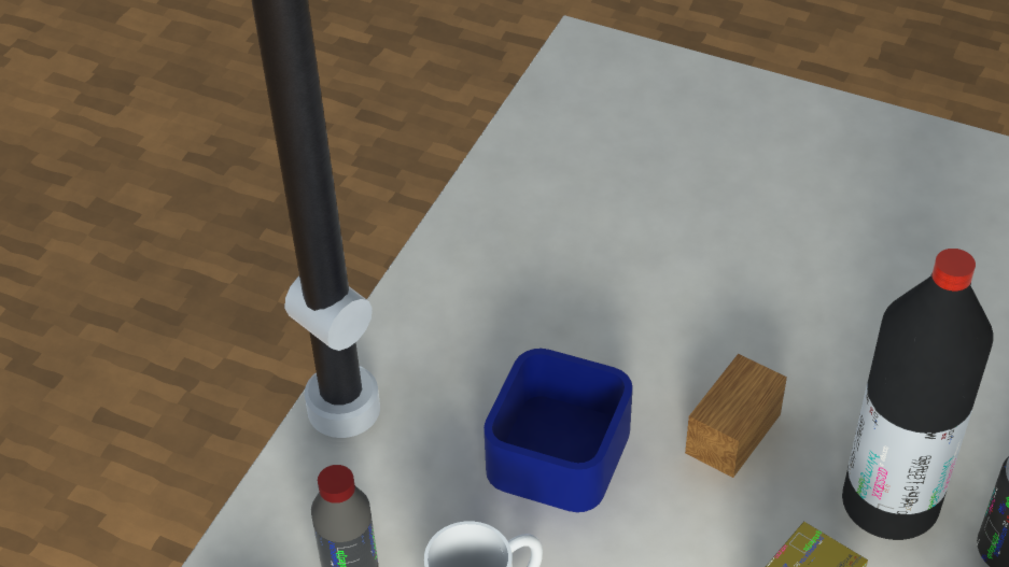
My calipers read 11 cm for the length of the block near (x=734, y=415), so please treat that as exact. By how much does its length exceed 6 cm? 5 cm
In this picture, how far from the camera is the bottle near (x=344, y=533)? 145 cm
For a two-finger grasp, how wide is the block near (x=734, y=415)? 7 cm
